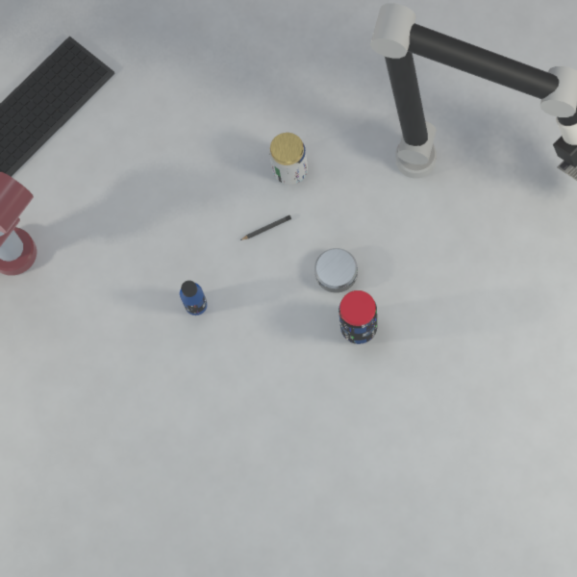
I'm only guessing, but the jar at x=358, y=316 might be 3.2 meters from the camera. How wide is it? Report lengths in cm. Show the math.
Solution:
Distance from the camera: about 256.4 cm
Edge pixels: (339, 317), (376, 317)
Apparent size = 376 - 339 = 37 px
Focal length: about 1370 px
Actual size = distance from the camera * apparent size / focal length = 256.4 * 37 / 1370 = 6.9 cm
